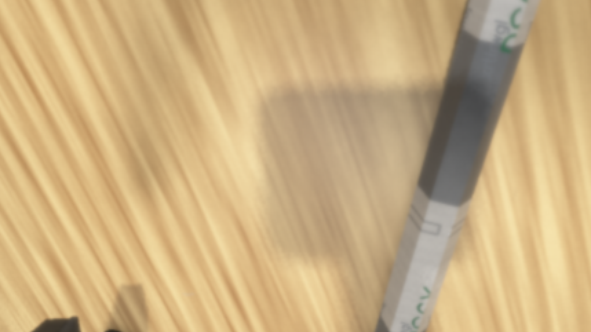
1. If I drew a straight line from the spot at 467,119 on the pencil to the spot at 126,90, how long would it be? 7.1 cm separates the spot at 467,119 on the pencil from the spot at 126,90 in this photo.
The straight-line distance between the spot at 467,119 on the pencil and the spot at 126,90 is 7.1 cm.
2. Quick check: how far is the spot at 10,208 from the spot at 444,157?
In the real scene, the spot at 10,208 and the spot at 444,157 are separated by 10.8 cm, point to point.
